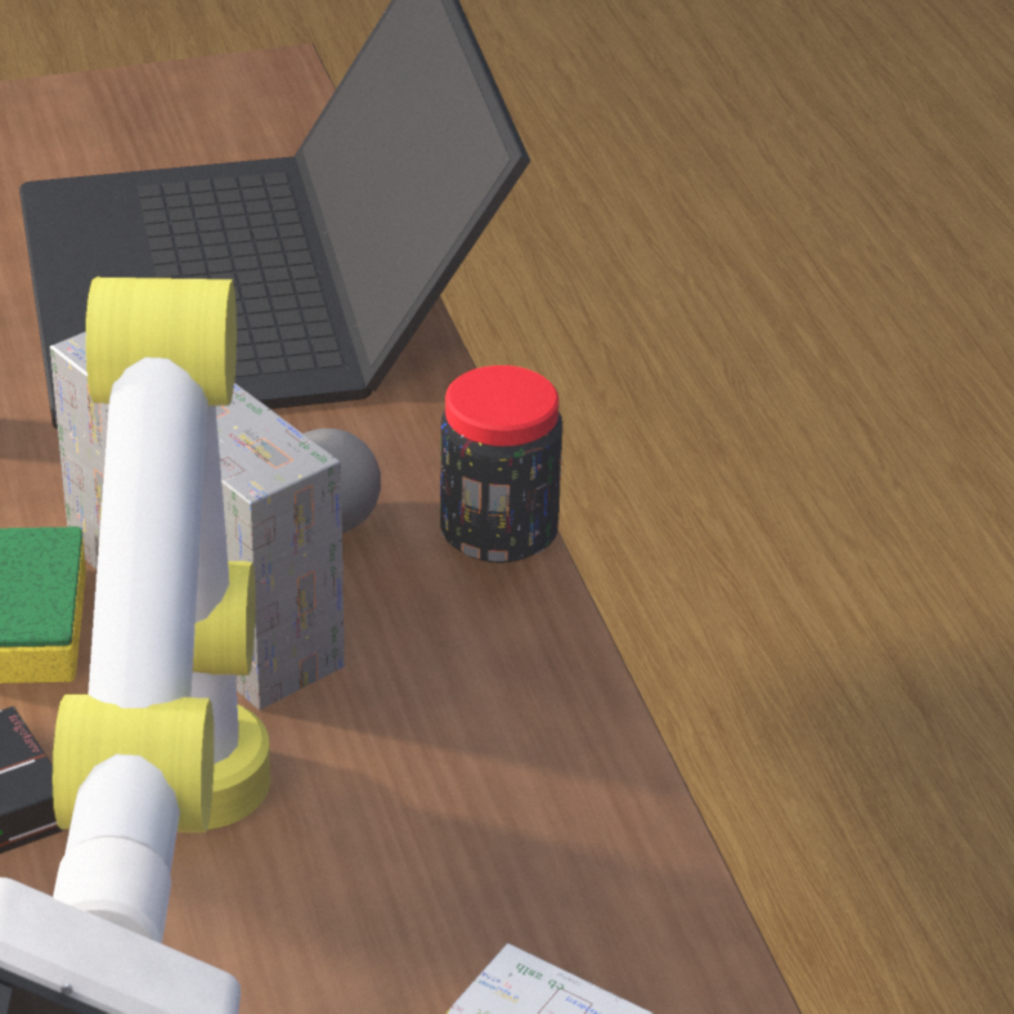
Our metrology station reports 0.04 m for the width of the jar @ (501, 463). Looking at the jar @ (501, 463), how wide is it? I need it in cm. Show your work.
Actual size = 4.0 cm, as given
So the width is 4.0 cm.
